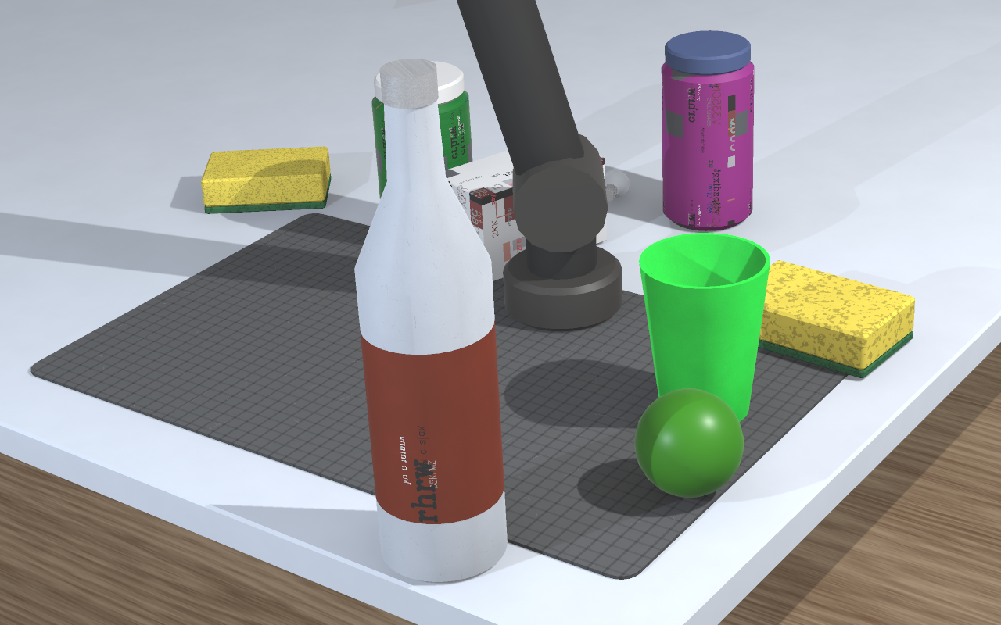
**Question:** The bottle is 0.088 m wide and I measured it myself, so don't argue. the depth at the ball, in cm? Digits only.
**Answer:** 132.8

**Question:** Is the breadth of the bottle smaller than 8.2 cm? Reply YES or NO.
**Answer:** NO

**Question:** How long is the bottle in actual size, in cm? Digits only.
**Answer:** 36.4

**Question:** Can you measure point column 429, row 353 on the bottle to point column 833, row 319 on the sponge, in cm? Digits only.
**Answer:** 44.8

